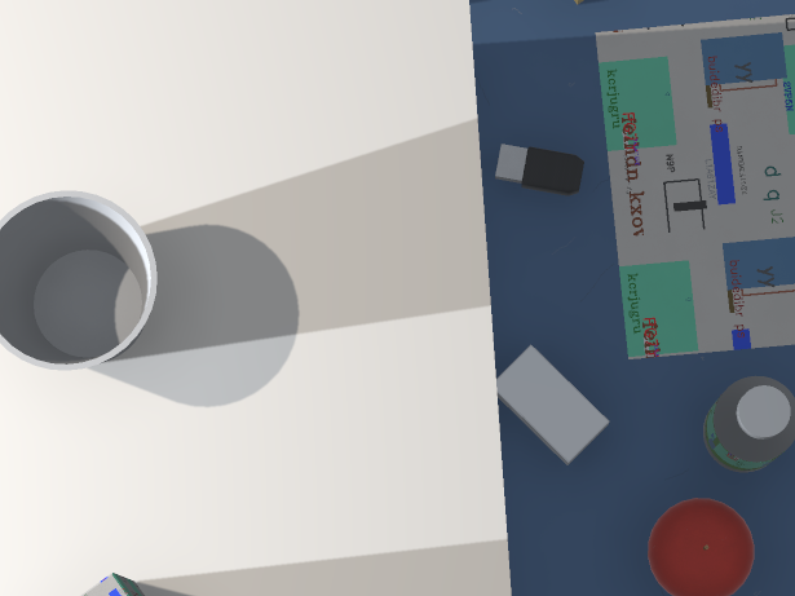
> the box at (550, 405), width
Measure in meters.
0.04
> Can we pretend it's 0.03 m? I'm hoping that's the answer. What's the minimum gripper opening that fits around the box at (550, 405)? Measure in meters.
0.04
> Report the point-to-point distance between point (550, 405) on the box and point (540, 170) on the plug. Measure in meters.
0.15
